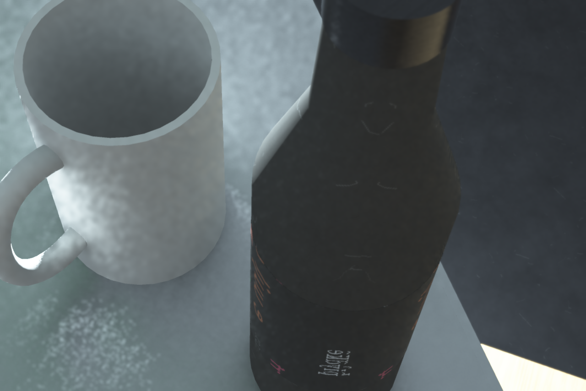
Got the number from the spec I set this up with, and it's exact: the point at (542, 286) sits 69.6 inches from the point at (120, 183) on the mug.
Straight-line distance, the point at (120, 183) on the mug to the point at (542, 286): 69.6 inches.
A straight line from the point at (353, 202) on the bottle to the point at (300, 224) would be 0.9 inches long.
